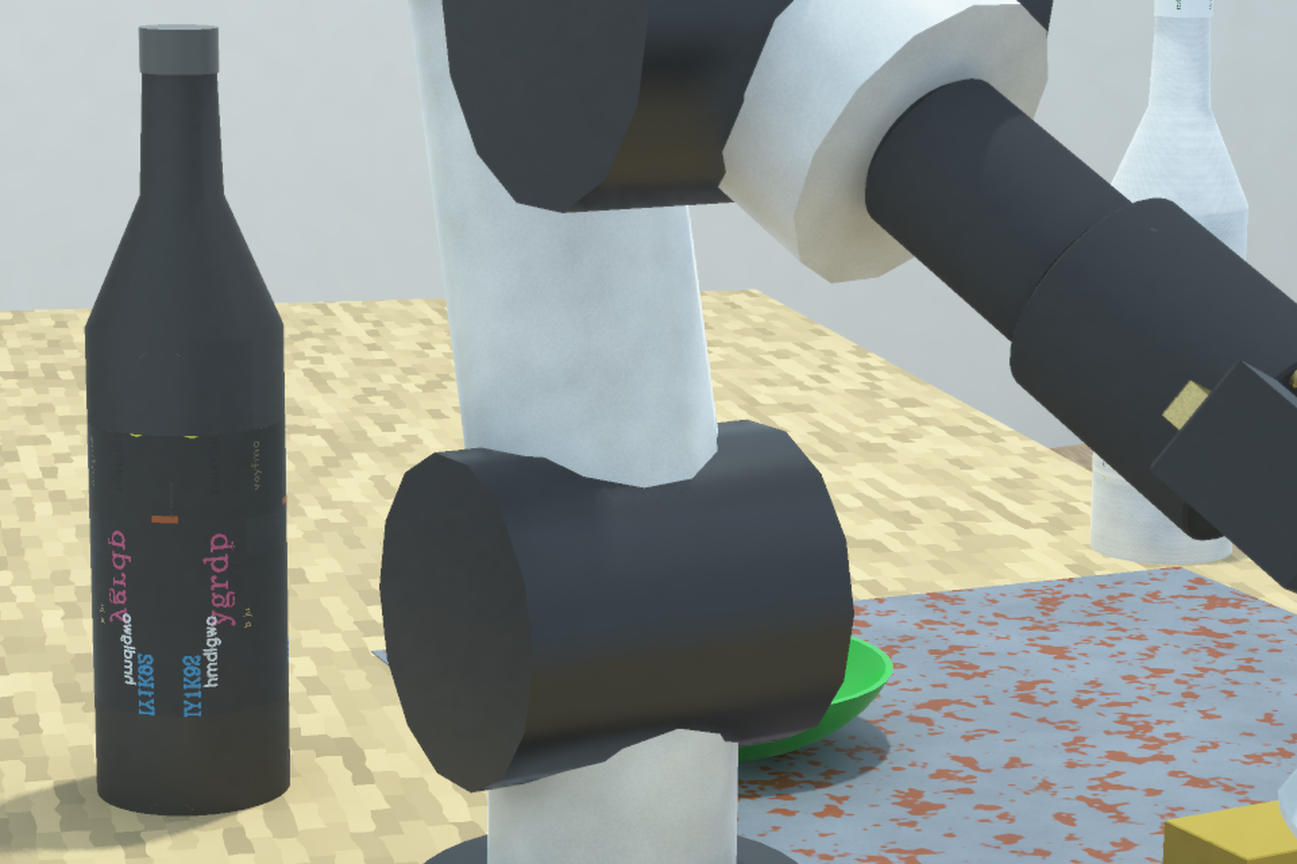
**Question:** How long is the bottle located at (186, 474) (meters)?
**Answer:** 0.303

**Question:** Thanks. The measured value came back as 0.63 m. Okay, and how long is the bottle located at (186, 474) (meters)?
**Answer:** 0.63

